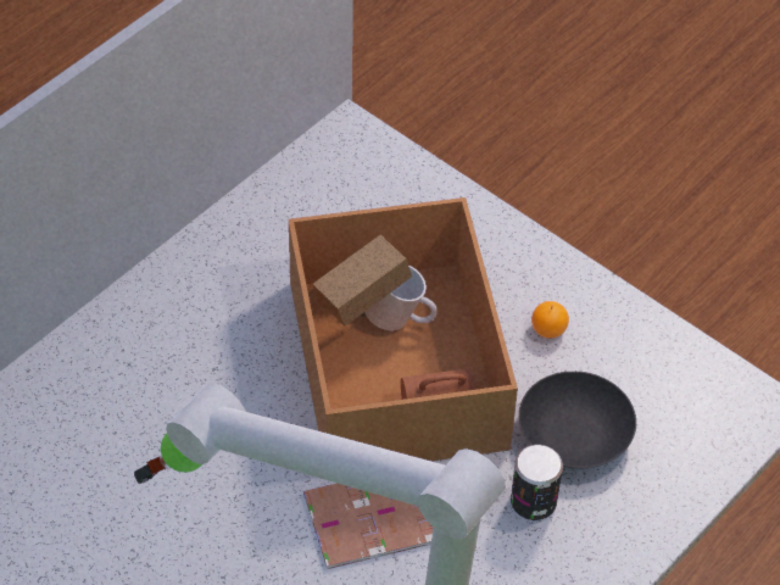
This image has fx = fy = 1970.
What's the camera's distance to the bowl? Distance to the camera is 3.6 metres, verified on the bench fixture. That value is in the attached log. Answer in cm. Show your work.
Depth = 360.0 cm (your figure)
Answer: 360.0 cm
